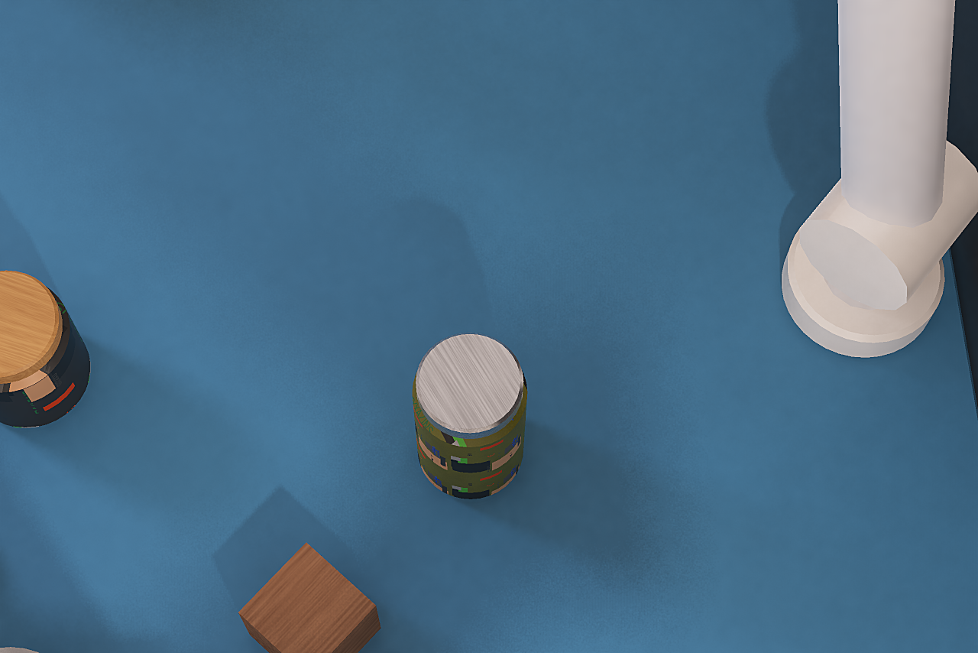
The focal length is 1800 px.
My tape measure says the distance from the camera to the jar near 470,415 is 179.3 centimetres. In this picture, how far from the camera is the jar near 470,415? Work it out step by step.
Depth ≈ 179.3 cm (as stated)
So the depth is 179.3 cm.
